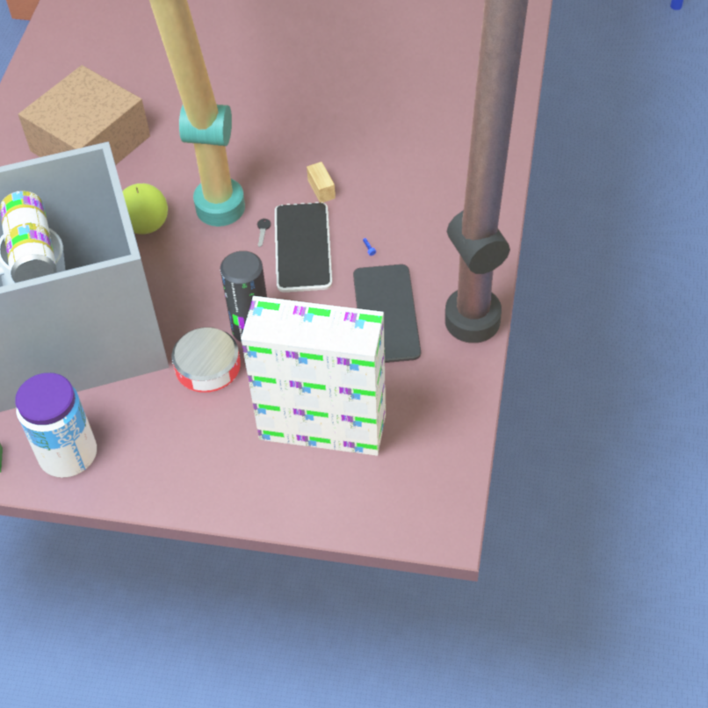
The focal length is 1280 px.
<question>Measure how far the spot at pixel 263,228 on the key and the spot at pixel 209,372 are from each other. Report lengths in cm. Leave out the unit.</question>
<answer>27</answer>
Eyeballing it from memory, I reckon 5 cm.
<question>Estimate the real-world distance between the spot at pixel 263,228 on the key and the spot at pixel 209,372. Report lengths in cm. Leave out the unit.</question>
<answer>27</answer>
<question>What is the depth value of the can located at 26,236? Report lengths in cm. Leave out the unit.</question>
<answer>152</answer>
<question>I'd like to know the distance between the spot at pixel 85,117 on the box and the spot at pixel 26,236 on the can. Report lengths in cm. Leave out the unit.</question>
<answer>37</answer>
